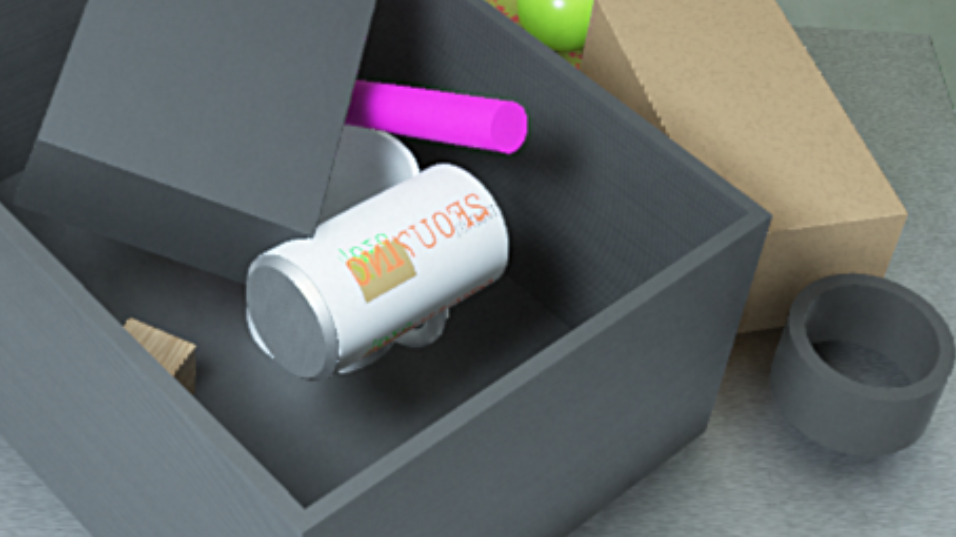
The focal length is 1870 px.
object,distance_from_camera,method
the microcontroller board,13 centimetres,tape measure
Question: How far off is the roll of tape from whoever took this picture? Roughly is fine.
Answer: 109 centimetres

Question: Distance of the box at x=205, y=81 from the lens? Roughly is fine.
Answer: 90 centimetres

